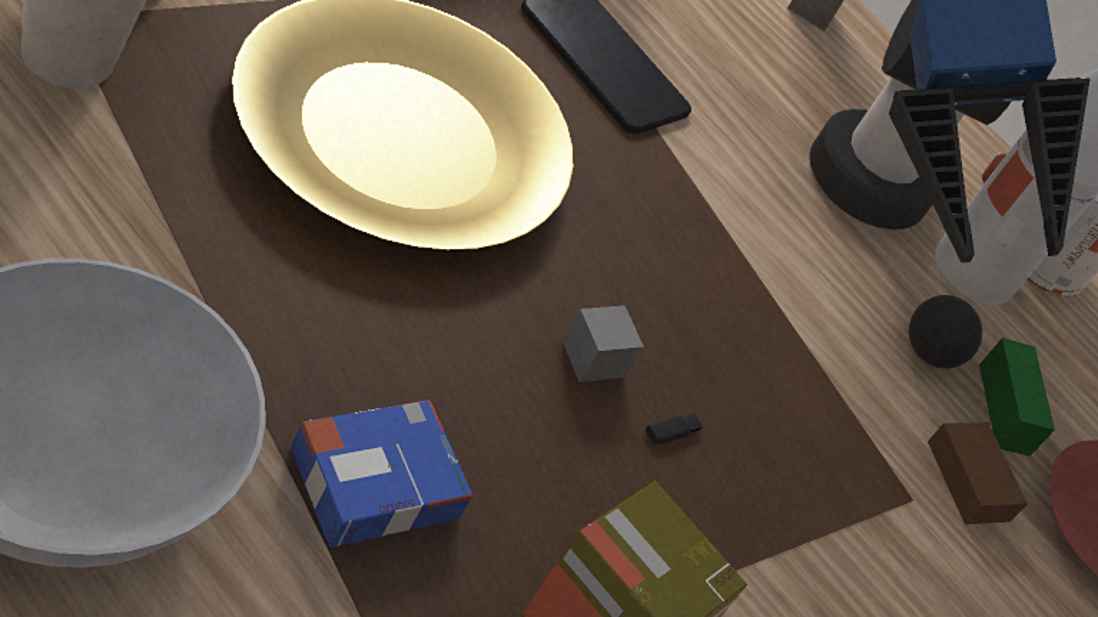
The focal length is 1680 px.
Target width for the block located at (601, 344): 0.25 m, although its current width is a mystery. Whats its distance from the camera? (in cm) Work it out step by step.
Real size ~ 4.9 cm
Edges: (569, 357), (634, 329)
Size in the image = sqrt((634 - 569)**2 + (357 - 329)**2) = 71 px
Distance from the camera = focal length * real size / size in the image = 1680 * 4.9 / 71 = 115.9 cm
